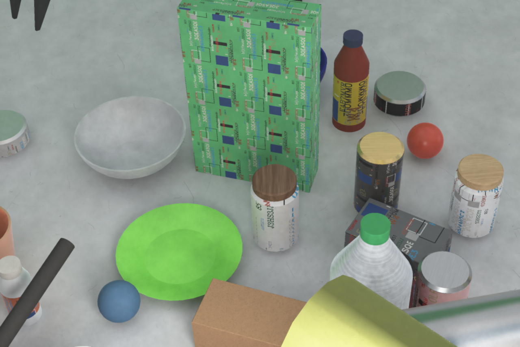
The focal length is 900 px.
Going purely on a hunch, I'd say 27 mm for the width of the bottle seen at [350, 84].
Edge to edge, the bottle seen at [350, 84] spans 54 mm.
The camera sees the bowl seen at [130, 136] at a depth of 1460 mm.
